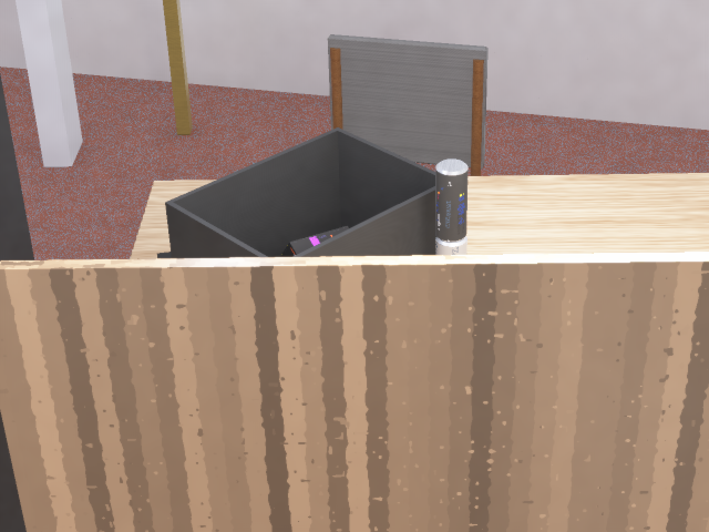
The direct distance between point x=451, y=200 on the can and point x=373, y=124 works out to 1.4 m.
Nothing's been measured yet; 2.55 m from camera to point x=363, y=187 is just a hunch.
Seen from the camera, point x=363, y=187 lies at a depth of 2.46 m.
